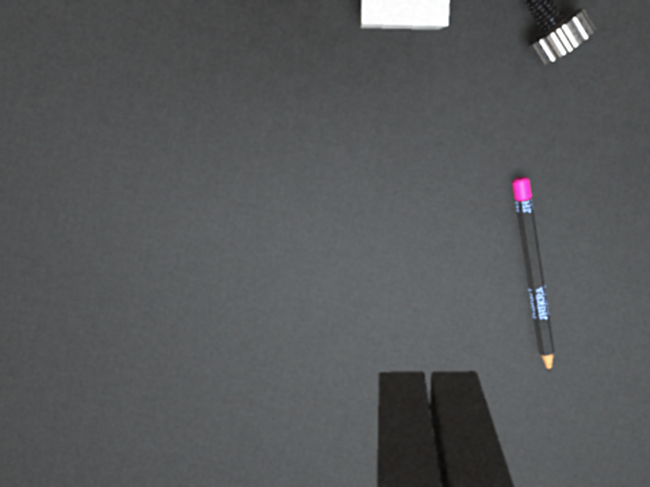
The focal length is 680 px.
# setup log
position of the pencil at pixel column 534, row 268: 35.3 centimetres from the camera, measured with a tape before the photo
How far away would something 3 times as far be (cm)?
105.9 centimetres
